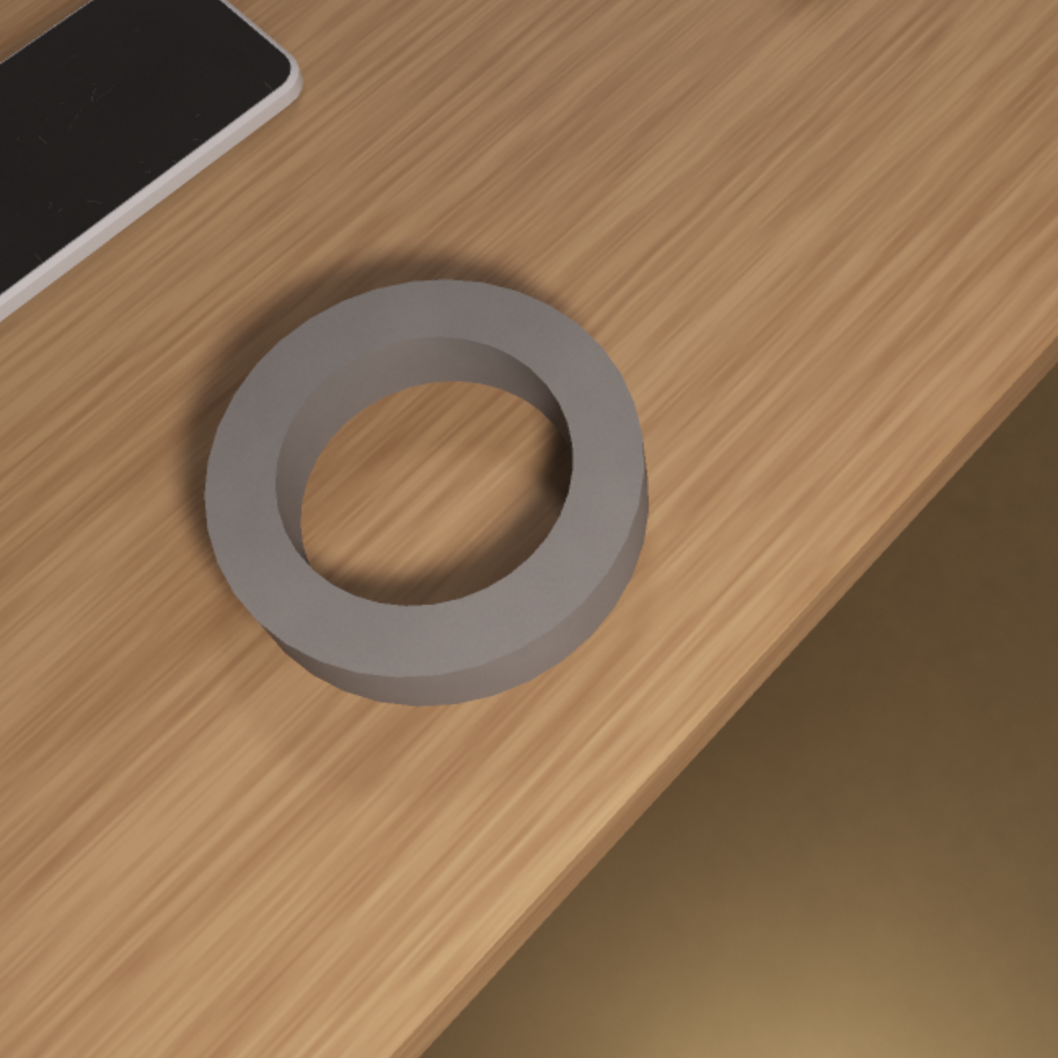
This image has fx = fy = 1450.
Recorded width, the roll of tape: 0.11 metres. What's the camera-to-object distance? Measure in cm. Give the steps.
Actual size ≈ 11.0 cm, as given
Edges: (266, 629), (602, 350)
Apparent size = √((602 − 266)² + (629 − 350)²) = 437 px
Distance = focal length × actual size ÷ apparent size = 1450 × 11.0 ÷ 437 = 36.5 cm
